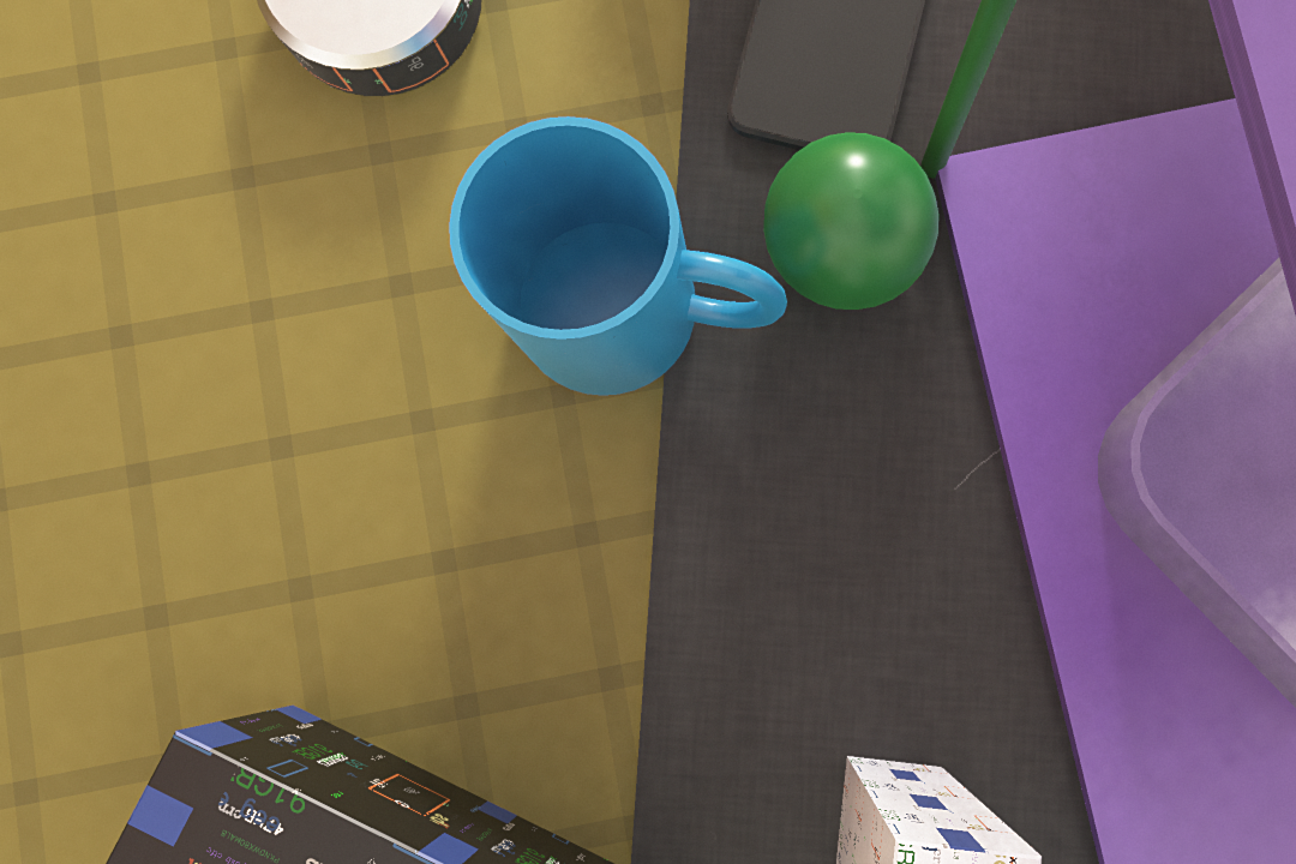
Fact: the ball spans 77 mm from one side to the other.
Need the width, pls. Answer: 77 mm
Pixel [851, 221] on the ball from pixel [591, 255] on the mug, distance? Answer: 143 mm
